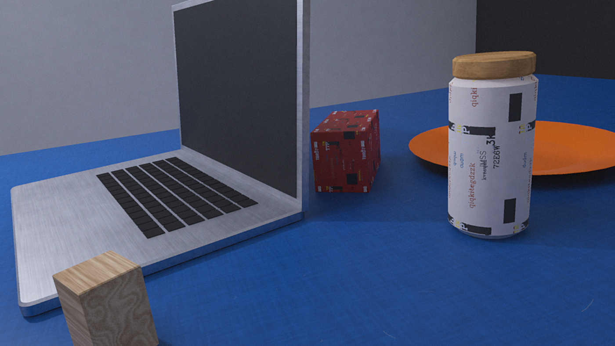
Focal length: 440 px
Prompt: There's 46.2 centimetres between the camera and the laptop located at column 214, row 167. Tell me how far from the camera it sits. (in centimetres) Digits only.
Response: 46.2

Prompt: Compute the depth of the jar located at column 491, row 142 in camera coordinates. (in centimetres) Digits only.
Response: 25.9

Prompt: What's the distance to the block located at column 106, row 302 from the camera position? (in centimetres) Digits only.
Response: 19

